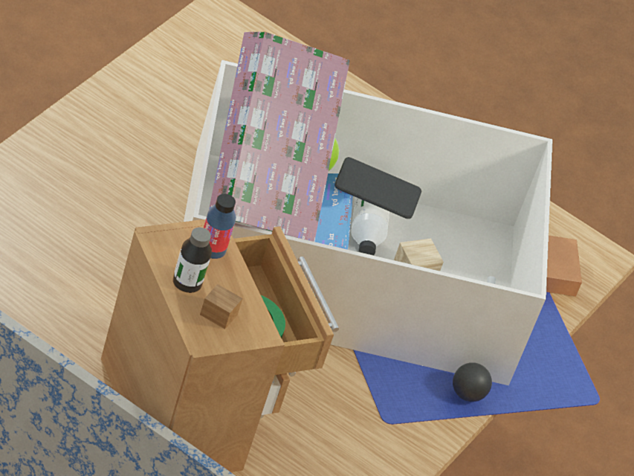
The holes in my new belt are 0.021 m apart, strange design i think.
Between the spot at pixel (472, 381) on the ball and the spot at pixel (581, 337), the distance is 1.19 m.
